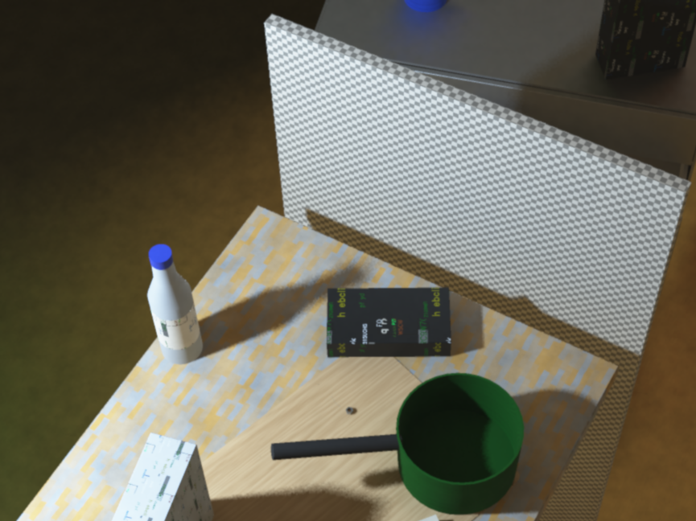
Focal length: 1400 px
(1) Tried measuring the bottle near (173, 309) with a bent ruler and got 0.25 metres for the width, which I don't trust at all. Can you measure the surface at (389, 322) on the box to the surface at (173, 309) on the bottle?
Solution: about 0.31 metres
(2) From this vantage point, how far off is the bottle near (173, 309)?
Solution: about 1.91 metres
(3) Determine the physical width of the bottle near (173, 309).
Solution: about 0.06 metres
